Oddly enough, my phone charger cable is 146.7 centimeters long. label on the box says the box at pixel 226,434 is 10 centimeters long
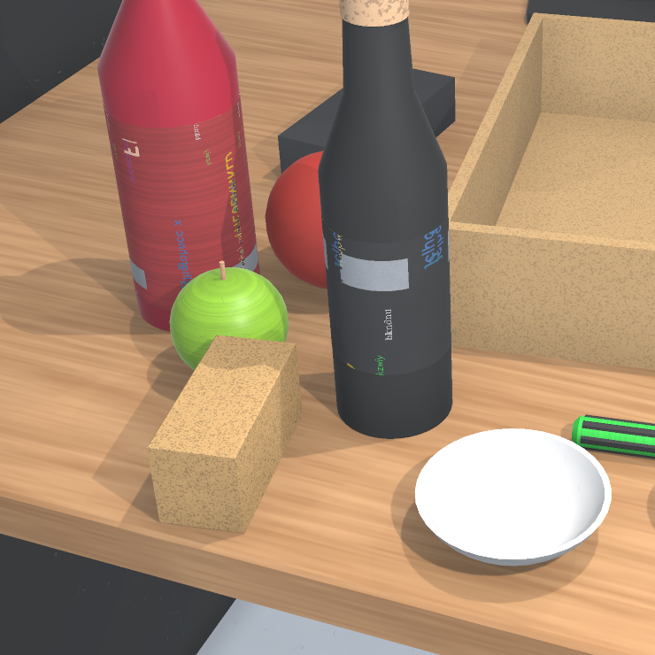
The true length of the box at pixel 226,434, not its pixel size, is 10 centimeters.
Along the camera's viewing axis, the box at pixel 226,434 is 63.6 centimeters out.
